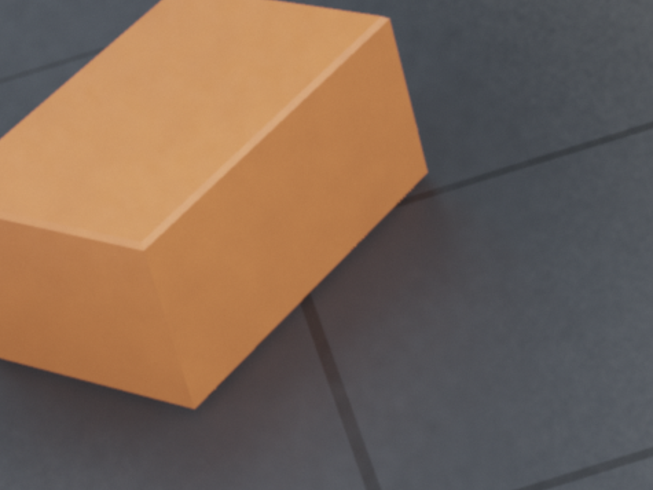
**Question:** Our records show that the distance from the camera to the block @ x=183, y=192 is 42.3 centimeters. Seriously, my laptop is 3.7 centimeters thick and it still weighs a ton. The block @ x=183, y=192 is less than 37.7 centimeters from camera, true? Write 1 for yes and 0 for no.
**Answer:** 0

